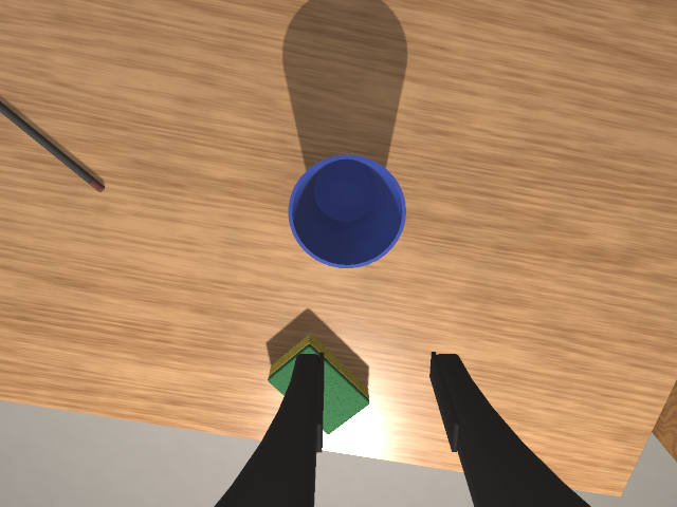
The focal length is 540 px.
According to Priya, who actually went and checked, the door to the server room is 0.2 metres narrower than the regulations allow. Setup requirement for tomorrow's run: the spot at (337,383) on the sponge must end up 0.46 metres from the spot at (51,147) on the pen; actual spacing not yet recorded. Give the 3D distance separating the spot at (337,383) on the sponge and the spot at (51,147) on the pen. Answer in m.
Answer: approx 0.34 metres
